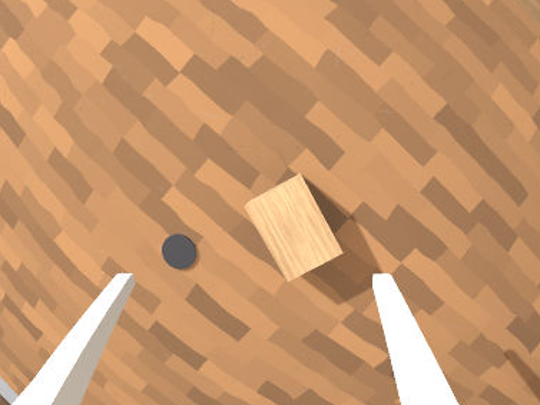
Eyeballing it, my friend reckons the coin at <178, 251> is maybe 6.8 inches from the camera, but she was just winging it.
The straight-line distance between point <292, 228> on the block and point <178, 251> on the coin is 3.3 inches.
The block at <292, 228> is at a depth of 7.6 inches.
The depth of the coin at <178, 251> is 9 inches.
